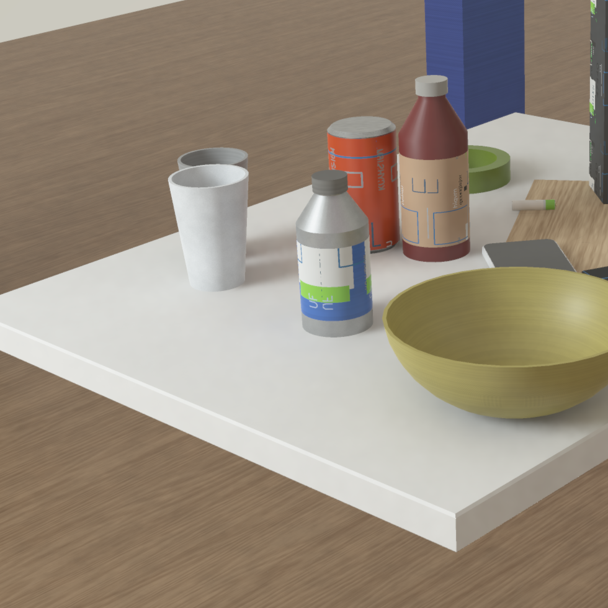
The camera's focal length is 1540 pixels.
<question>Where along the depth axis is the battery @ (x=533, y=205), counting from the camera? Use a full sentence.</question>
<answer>The camera depth at the battery @ (x=533, y=205) is 158 cm.</answer>
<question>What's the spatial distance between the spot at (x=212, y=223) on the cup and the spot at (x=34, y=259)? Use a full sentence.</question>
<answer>A string stretched from the spot at (x=212, y=223) on the cup to the spot at (x=34, y=259) would measure 247.6 cm.</answer>
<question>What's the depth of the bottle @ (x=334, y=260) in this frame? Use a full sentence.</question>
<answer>The z-distance from the camera to the bottle @ (x=334, y=260) is 128.4 cm.</answer>
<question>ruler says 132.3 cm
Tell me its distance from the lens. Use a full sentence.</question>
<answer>Relative to the camera, the bottle @ (x=334, y=260) sits at a depth of 132.3 cm.</answer>
